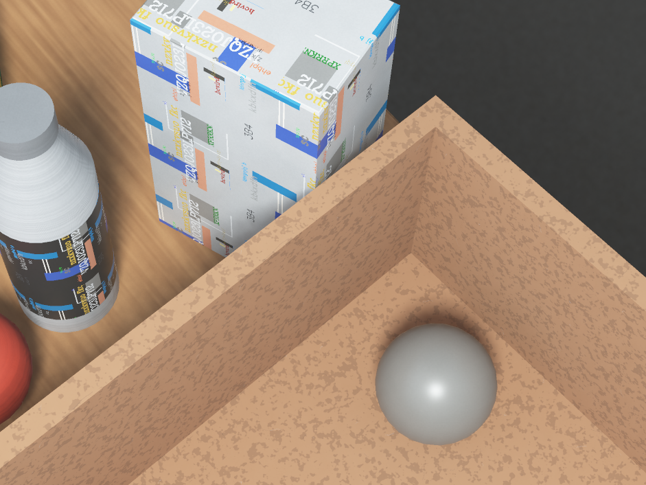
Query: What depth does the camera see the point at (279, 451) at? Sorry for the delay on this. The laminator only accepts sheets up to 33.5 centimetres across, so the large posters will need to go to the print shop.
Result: About 63.2 centimetres.
